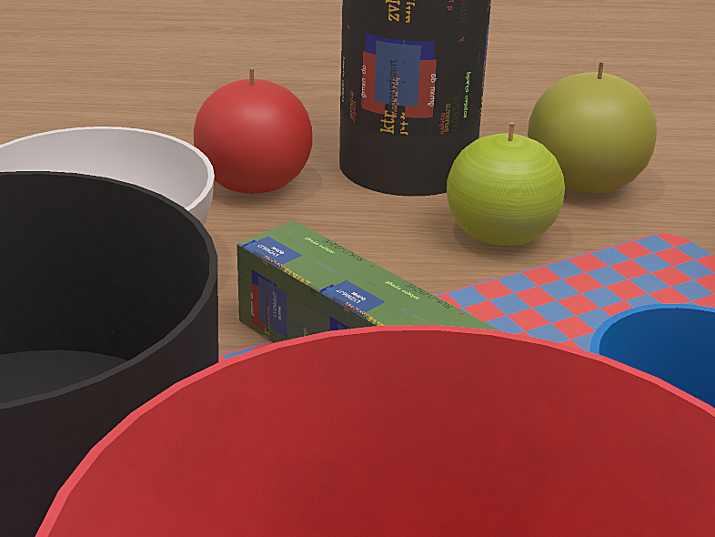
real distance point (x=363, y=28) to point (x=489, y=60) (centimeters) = 26.8
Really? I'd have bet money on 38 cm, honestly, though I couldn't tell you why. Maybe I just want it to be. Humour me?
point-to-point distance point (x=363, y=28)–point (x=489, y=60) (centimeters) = 26.8
